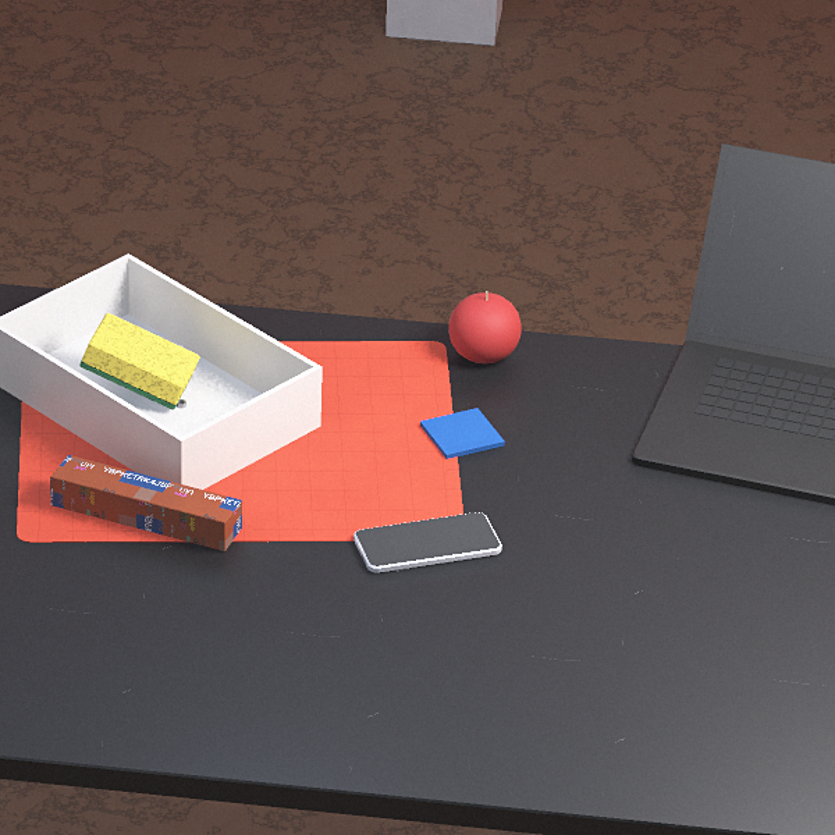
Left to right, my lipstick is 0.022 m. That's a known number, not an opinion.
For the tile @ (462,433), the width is 0.07 m.
